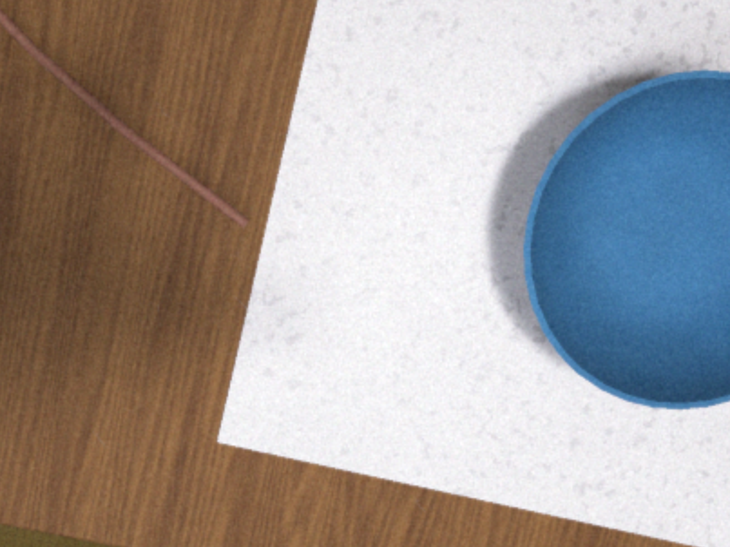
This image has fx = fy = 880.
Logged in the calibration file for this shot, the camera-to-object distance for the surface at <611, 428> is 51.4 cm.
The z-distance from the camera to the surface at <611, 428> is 51.4 cm.
